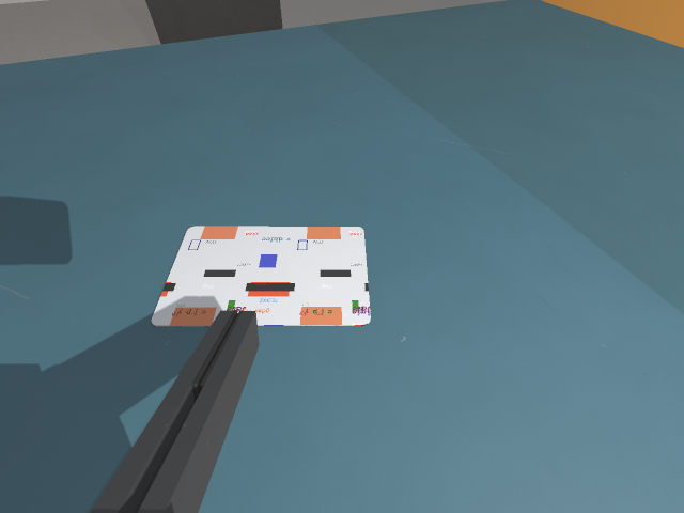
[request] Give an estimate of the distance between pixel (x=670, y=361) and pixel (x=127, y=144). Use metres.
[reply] 0.292
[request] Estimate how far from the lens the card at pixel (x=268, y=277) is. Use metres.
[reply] 0.143
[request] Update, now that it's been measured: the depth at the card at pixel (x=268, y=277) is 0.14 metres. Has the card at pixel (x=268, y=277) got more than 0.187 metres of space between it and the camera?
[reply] nope
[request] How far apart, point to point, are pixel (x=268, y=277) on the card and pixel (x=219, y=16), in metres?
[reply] 2.351
